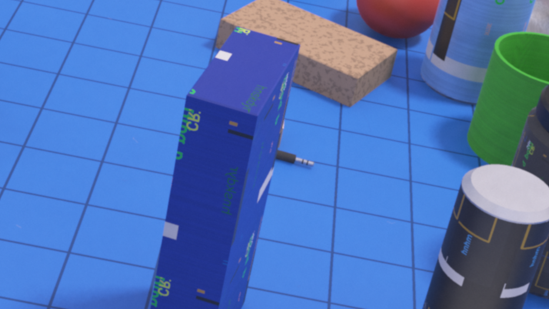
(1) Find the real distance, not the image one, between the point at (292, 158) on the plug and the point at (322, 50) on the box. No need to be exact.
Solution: Around 14 centimeters, point to point.
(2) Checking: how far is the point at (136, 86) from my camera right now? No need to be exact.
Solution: Estimated at 98 centimeters.
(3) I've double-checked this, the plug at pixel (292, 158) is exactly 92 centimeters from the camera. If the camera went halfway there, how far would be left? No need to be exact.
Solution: It works out to 46 centimeters.
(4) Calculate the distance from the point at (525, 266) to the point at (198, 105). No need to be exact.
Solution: It comes to 20 centimeters.
